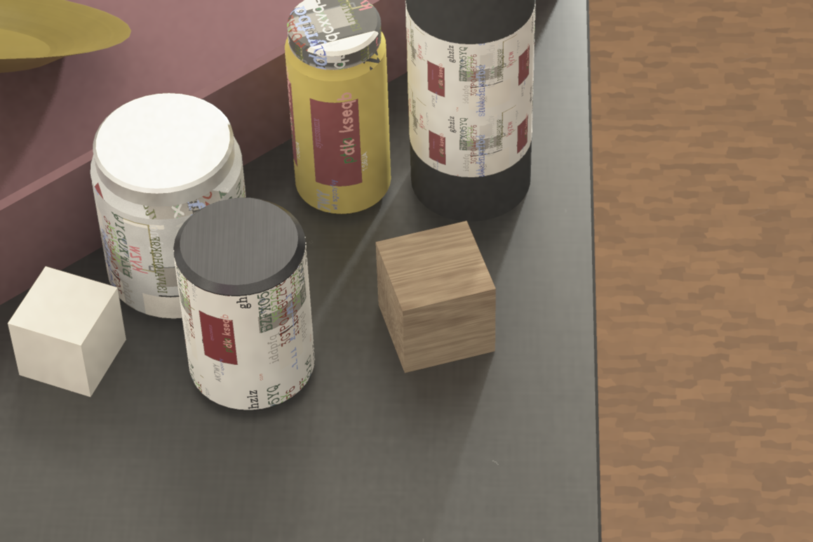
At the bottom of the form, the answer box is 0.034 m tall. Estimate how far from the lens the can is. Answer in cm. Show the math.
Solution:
Real size ≈ 12.6 cm
Edge pixels: (235, 198), (254, 410)
Size in the image = √((254 − 235)² + (410 − 198)²) = 213 px
Focal length ≈ 2410 px
Depth = focal length × real size / size in the image = 2410 × 12.6 / 213 = 142.6 cm
